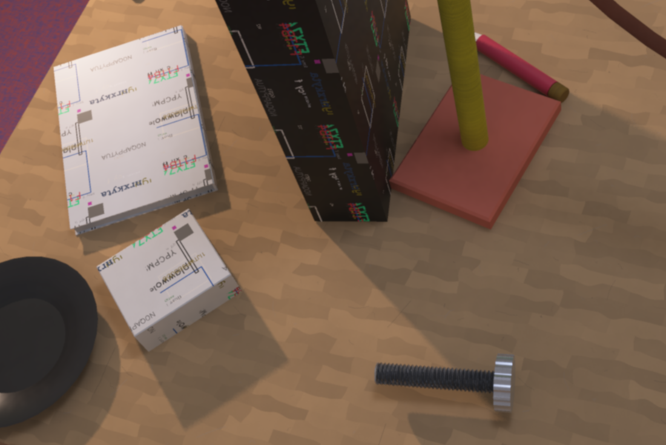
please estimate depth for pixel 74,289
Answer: Around 0.773 m
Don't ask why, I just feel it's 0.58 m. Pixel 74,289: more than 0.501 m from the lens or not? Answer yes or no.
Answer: Yes
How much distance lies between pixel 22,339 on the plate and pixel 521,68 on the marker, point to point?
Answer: Around 0.448 m
